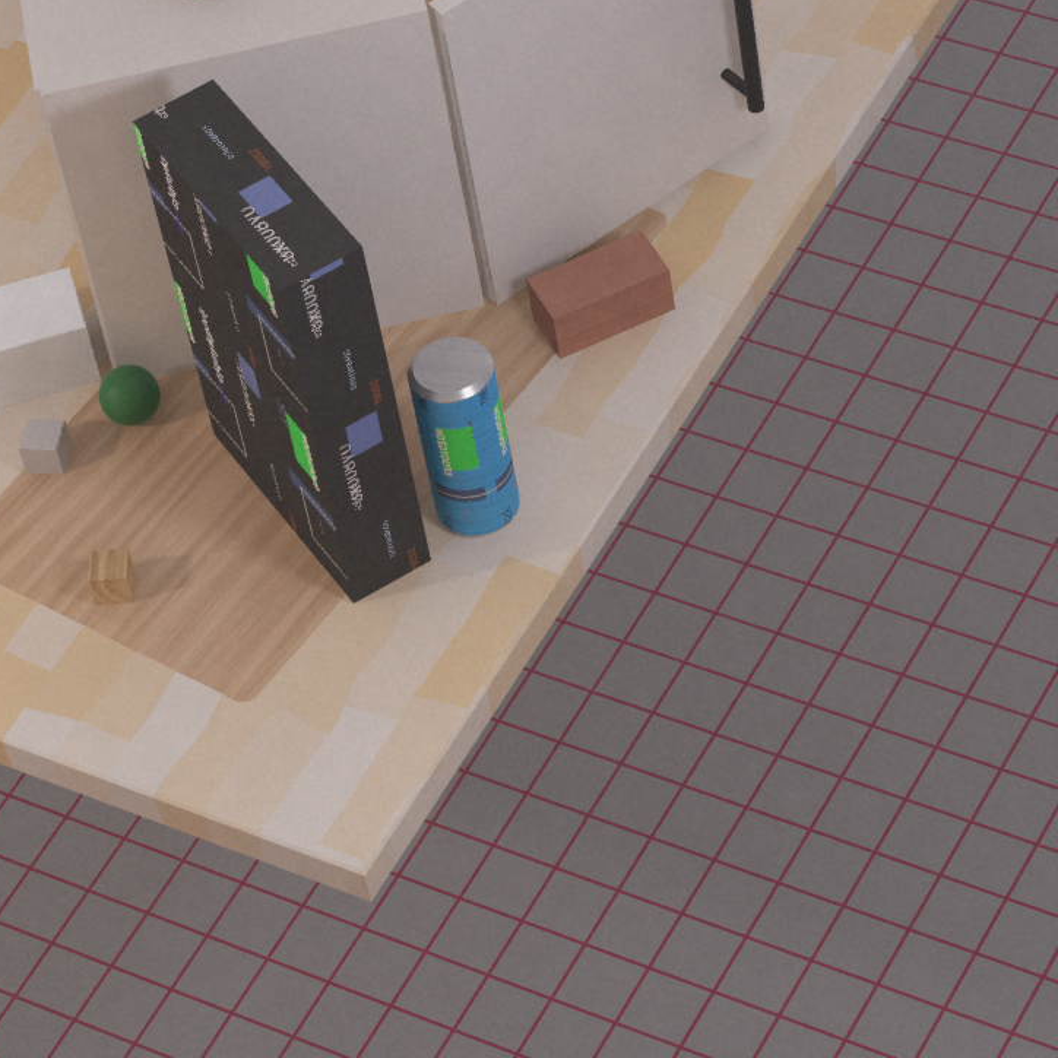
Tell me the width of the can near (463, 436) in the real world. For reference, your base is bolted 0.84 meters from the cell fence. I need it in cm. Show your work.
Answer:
Depth: about 302.4 cm
Endpoints: (422, 445), (505, 428)
Apparent span = sqrt((505 - 422)^2 + (445 - 428)^2) = 85 px
Focal length: about 4950 px
Real span = depth * apparent span / focal length = 302.4 * 85 / 4950 = 5.2 cm
